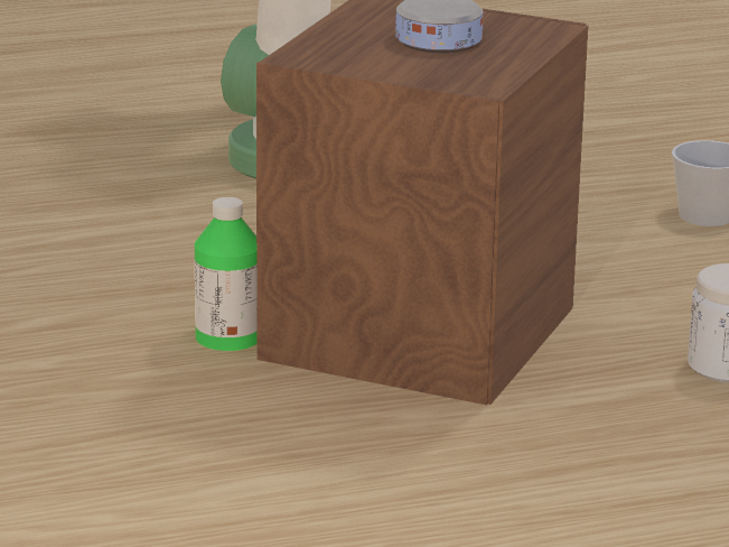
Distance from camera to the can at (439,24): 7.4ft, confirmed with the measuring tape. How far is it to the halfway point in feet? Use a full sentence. Going by the figure you gave, it's 3.7ft.
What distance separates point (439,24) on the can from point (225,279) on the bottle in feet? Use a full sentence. The distance from point (439,24) on the can to point (225,279) on the bottle is 1ft.
